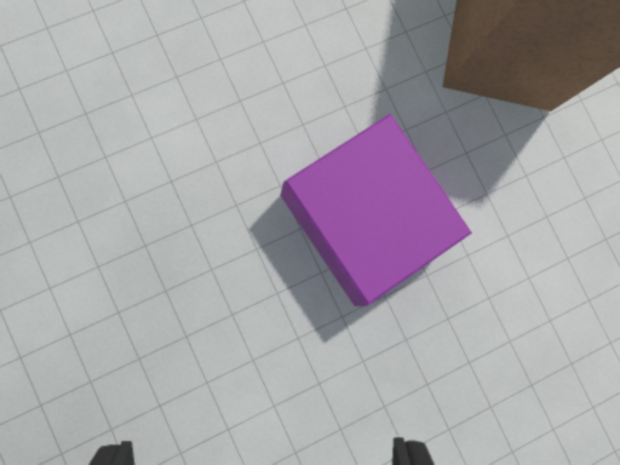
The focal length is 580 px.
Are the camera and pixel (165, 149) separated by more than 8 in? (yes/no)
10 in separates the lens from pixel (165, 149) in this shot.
yes
